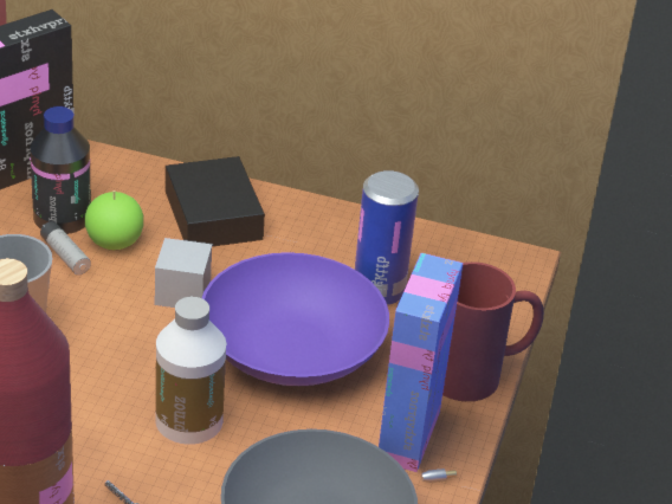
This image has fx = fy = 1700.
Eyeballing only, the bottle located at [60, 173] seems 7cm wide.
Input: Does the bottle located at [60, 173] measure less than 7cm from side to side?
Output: yes
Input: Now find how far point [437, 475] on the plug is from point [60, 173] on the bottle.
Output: 50cm
